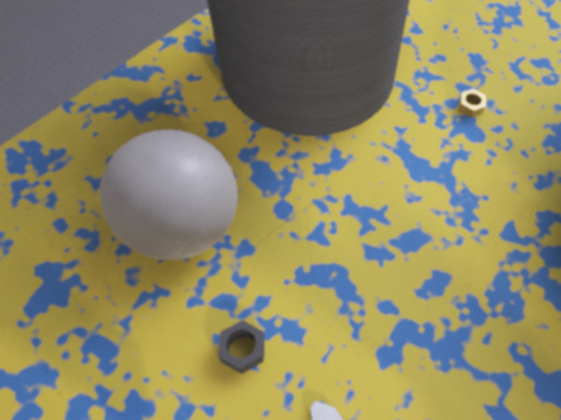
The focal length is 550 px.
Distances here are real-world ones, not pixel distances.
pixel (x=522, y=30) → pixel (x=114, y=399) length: 22.2 centimeters.
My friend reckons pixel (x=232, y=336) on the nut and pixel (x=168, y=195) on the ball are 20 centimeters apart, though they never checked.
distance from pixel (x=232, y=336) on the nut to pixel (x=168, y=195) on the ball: 4.6 centimeters.
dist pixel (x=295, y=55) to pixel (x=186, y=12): 118.7 centimeters.
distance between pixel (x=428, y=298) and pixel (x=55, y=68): 118.1 centimeters.
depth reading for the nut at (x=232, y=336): 16.6 centimeters.
